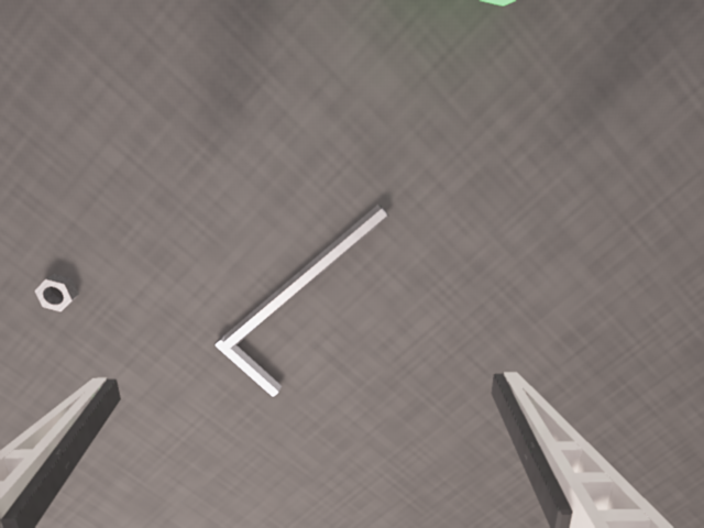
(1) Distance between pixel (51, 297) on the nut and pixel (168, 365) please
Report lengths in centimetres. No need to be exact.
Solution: 4 cm
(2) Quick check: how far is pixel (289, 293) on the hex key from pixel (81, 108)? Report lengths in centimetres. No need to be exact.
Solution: 8 cm
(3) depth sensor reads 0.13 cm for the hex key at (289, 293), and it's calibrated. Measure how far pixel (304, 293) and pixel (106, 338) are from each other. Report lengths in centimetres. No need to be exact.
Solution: 7 cm
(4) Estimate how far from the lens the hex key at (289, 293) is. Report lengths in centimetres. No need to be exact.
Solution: I think there's been a mix-up: it looks like 16 cm, not 0.13 cm.
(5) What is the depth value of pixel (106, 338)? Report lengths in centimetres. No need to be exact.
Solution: 17 cm
